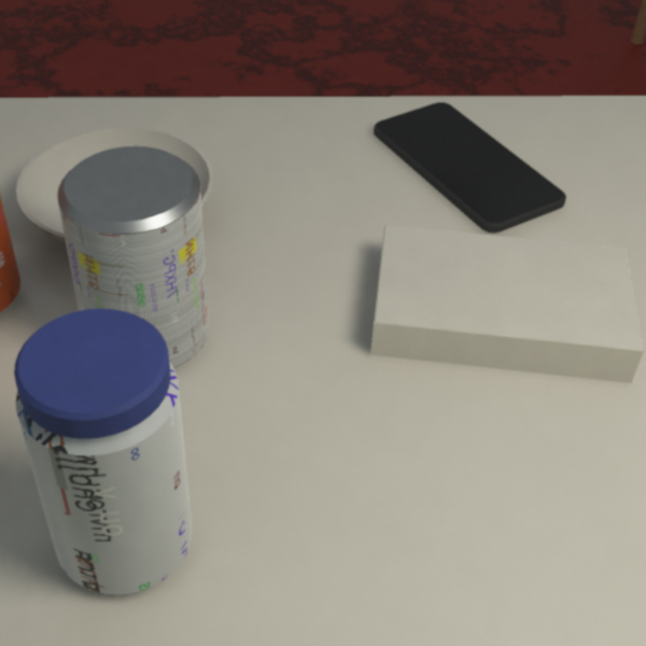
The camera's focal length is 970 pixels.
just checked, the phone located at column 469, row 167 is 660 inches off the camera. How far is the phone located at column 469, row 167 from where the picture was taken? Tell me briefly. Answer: That 660 inches doesn't fit this picture. I'd estimate 26.9 inches.
